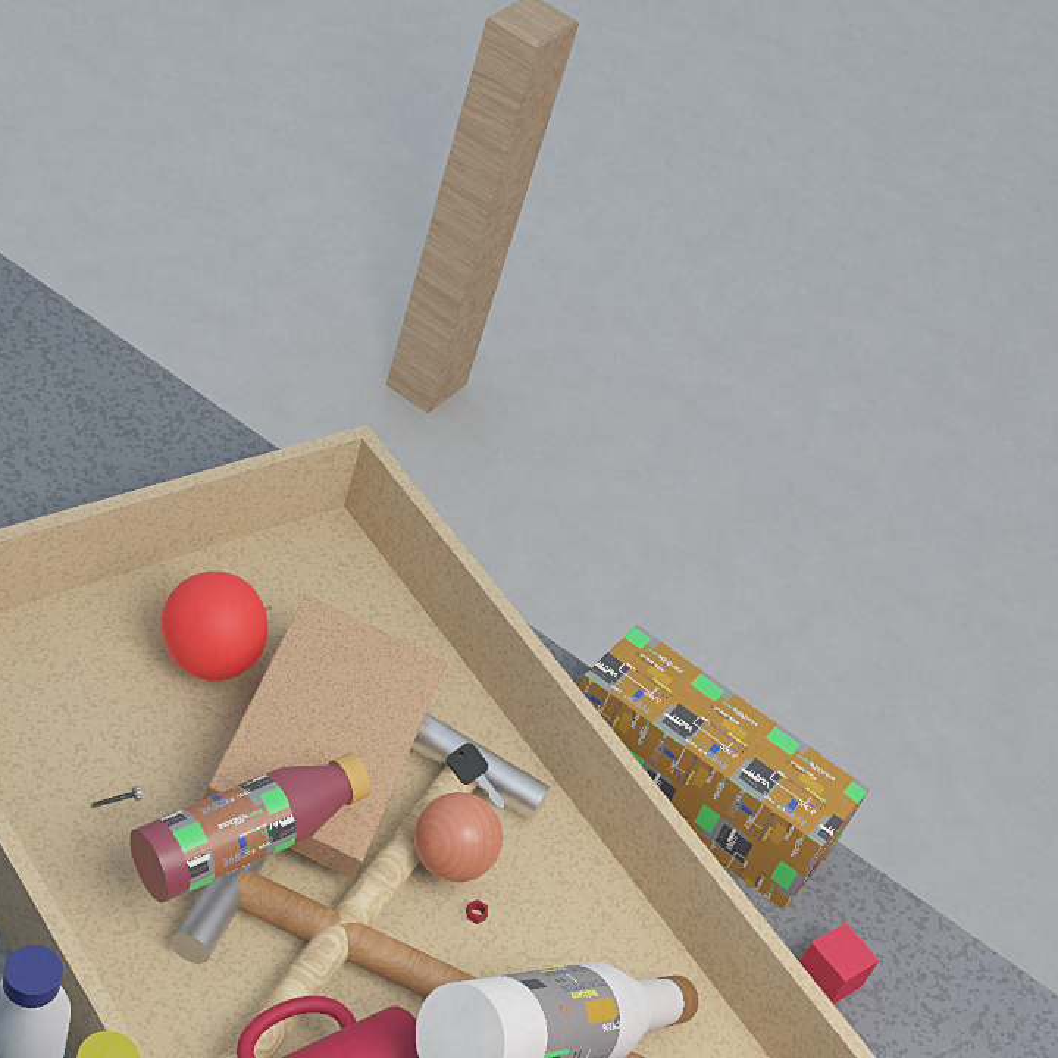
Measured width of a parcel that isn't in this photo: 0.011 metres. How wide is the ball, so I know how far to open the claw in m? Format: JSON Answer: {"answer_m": 0.054}
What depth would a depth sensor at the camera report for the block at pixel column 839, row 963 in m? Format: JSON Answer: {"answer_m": 1.283}
